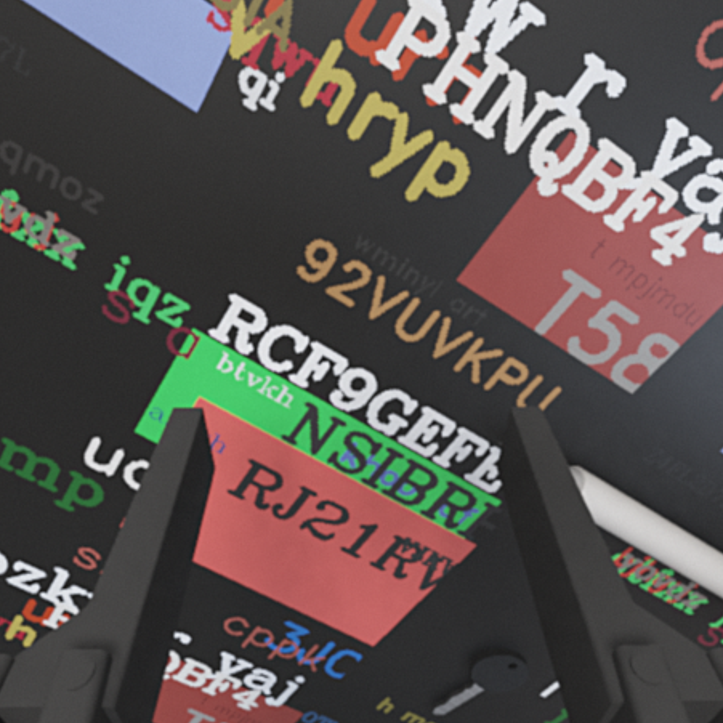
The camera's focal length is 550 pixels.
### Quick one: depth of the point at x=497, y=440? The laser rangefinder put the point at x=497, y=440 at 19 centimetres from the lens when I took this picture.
19 centimetres

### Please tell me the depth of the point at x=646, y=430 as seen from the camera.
18.6 centimetres

